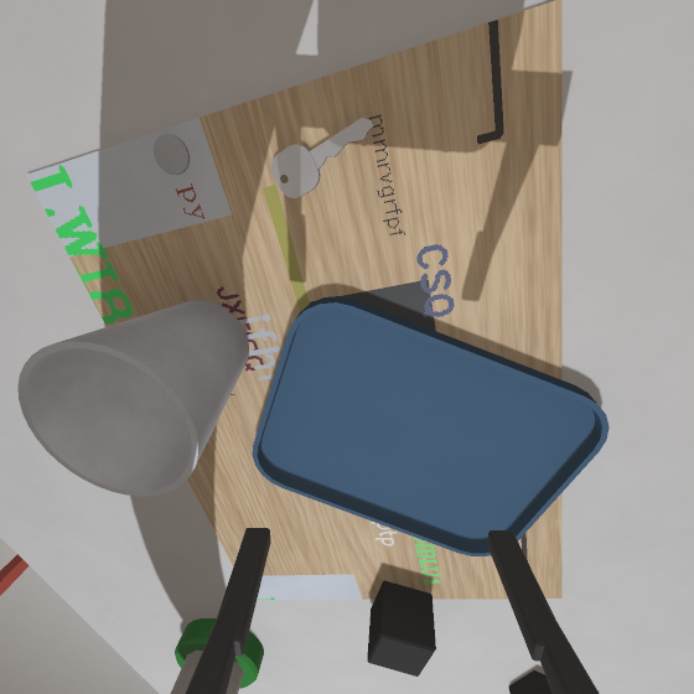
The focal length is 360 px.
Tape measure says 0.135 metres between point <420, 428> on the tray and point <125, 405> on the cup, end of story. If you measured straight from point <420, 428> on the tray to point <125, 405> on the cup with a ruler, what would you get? 0.135 metres
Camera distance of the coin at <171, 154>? 0.145 metres
